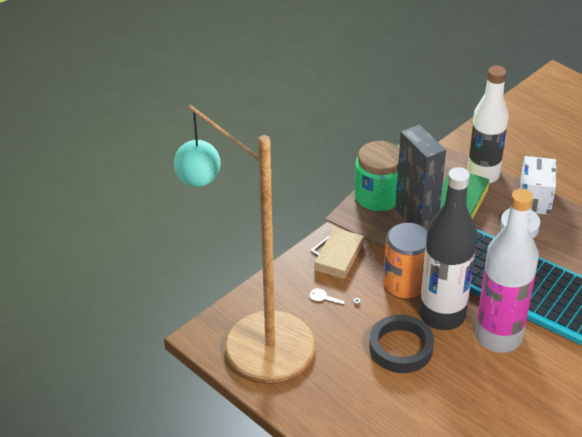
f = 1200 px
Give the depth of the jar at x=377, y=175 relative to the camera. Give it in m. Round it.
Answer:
2.1 metres
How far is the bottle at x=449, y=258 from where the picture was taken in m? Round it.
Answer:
1.8 metres
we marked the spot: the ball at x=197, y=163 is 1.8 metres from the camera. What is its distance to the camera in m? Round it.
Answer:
1.8 metres
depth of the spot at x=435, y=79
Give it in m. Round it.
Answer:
3.9 metres
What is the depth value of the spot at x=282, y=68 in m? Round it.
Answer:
4 metres
